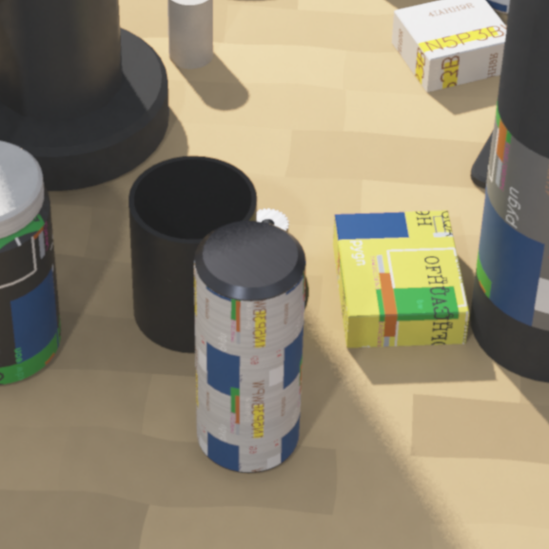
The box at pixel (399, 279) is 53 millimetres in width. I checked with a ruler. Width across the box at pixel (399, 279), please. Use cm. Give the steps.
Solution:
Real span: about 5.3 cm (from the question)
So the width is 5.3 cm.
